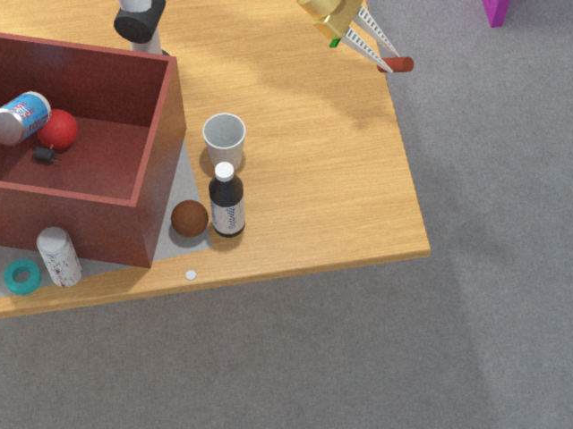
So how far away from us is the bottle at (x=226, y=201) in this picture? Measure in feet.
5.6 feet
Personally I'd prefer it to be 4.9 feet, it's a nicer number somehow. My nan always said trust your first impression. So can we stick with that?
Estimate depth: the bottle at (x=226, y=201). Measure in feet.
5.6 feet
